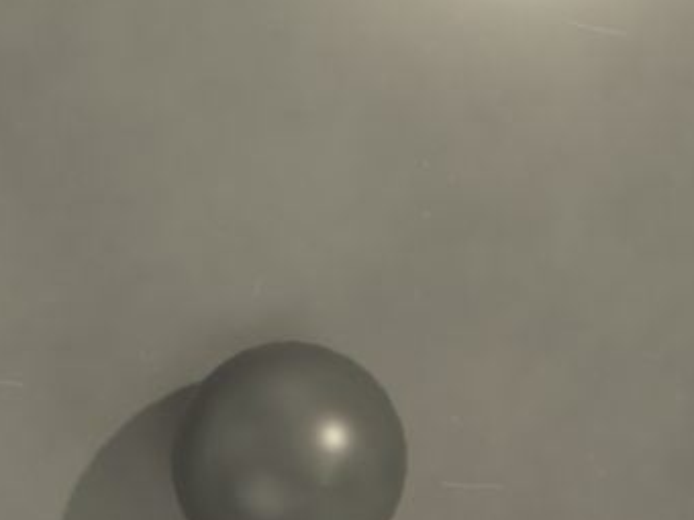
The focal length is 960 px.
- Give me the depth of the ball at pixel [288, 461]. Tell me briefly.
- Estimated at 238 mm.
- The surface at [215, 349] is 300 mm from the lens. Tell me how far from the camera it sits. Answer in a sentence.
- It's 300 mm away.
